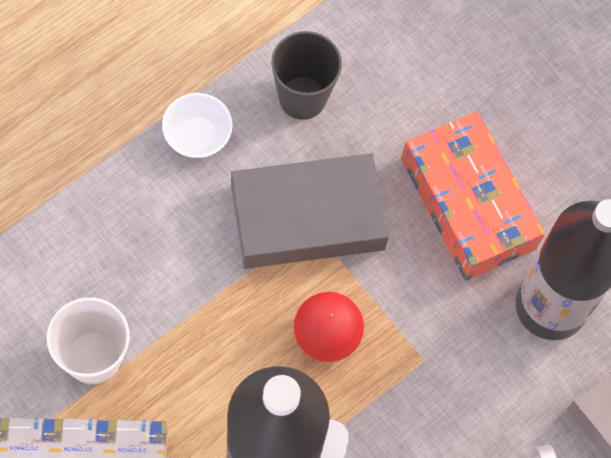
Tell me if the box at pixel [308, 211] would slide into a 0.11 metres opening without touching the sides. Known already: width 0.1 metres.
Yes.
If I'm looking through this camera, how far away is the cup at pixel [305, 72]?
1.75 metres.
